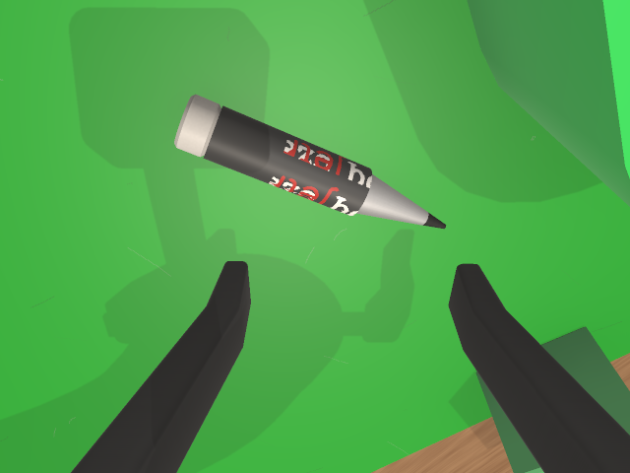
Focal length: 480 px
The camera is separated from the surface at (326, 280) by 18.6 centimetres.
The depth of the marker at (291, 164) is 14 centimetres.
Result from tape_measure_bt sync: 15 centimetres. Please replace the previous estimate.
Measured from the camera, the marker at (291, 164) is 15 centimetres away.
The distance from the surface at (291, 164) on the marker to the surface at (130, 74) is 5.7 centimetres.
